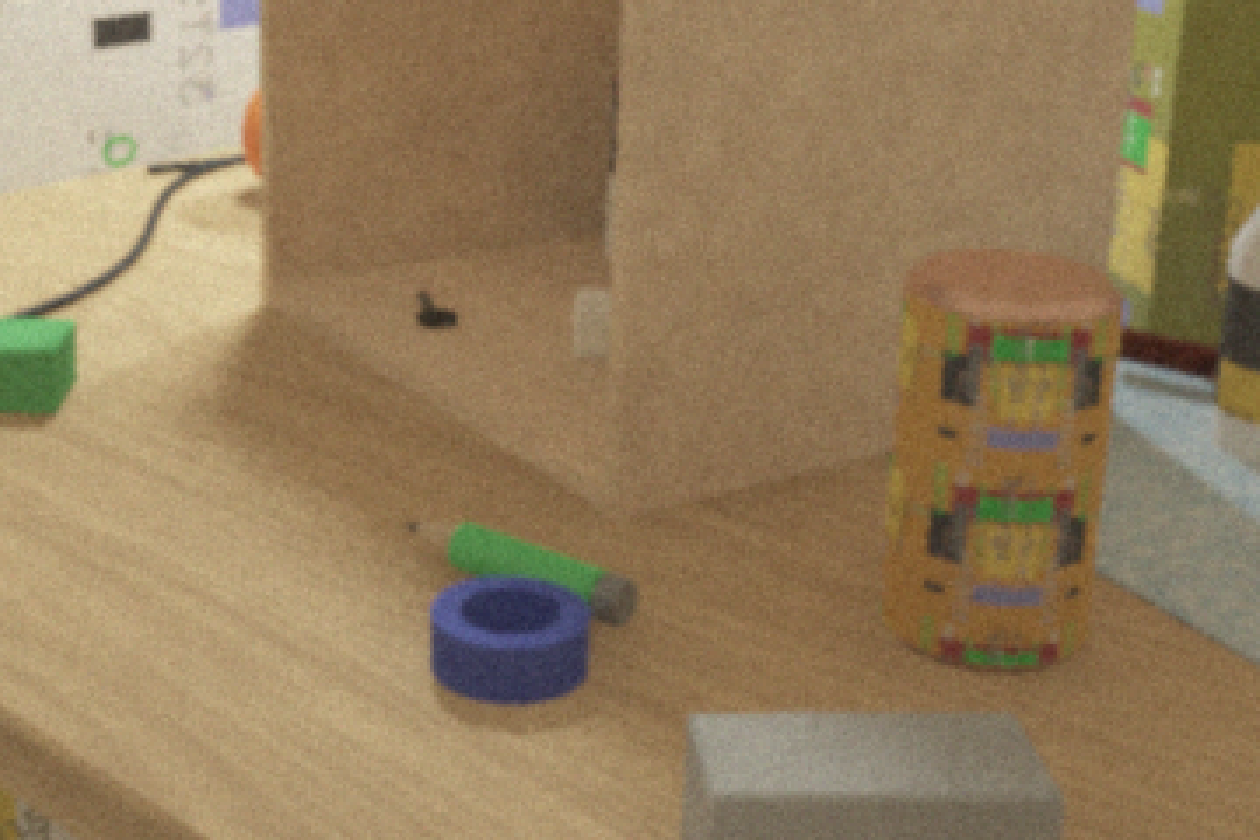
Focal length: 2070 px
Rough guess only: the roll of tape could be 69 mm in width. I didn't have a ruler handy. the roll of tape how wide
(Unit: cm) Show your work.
Depth ≈ 63.0 cm
Edge pixels: (432, 640), (589, 640)
Span in the image = 589 − 432 = 157 px
Physical span = depth × span in the image / focal length = 63.0 × 157 / 2070 = 4.8 cm
